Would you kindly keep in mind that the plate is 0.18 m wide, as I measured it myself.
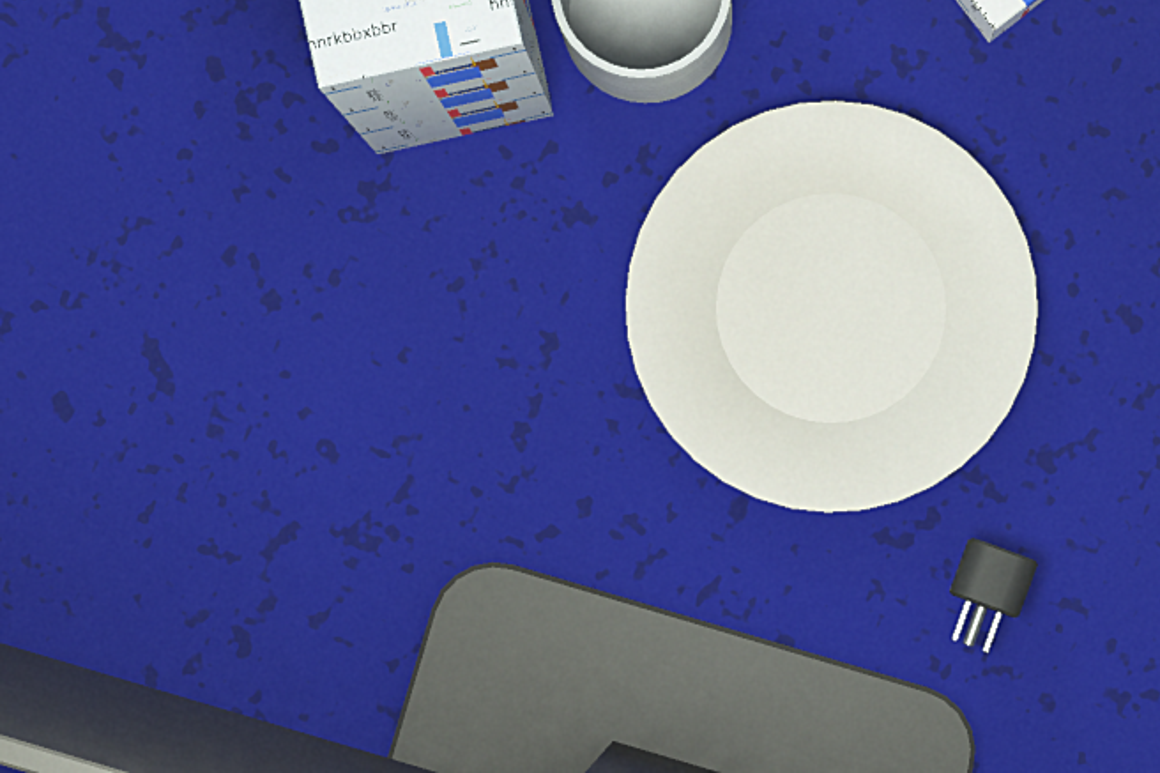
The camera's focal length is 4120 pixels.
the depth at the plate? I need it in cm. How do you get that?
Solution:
Actual span = 18.0 cm (as stated)
Edges: (648, 214), (1014, 397)
Span in the image = sqrt((1014 - 648)**2 + (397 - 214)**2) = 409 px
Depth = focal length * actual span / span in the image = 4120 * 18.0 / 409 = 181.3 cm
